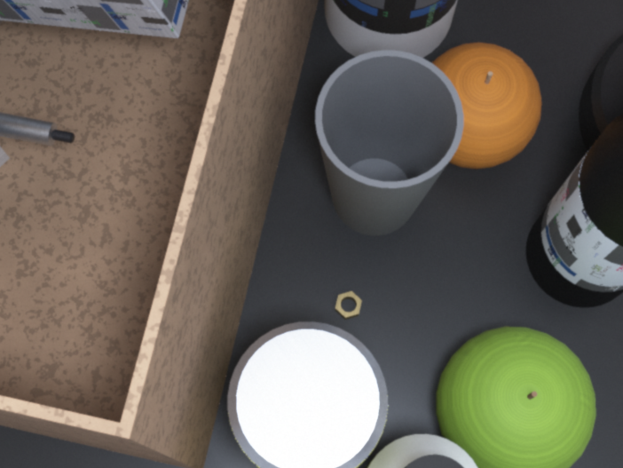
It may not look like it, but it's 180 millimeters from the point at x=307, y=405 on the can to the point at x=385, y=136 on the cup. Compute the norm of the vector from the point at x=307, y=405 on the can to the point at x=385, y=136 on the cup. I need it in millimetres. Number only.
180

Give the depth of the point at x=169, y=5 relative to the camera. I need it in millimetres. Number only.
450

